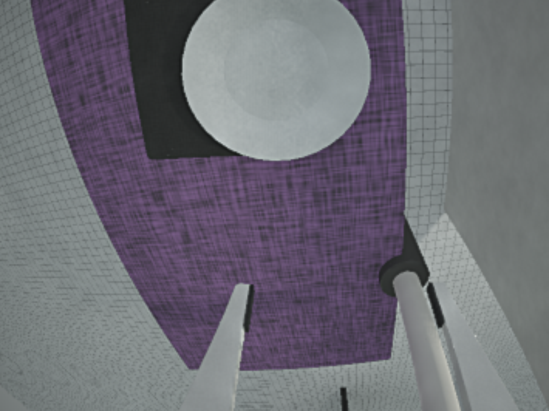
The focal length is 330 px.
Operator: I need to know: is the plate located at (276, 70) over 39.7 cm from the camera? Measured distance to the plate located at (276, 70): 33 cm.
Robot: no
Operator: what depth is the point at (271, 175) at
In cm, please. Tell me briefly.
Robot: 40.1 cm from the camera.
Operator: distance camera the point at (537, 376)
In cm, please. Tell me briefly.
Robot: 45.5 cm.
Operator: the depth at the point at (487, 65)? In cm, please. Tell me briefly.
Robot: The camera is 58.3 cm from the point at (487, 65).
